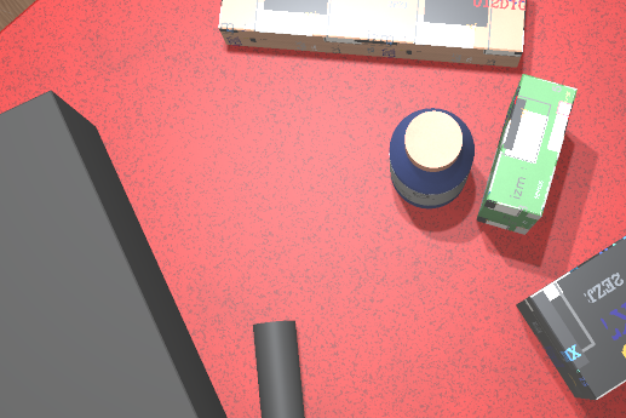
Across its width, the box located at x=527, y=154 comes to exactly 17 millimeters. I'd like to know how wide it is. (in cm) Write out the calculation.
Physical span ≈ 1.7 cm (given)
There's nothing to calculate: the width is 1.7 cm.
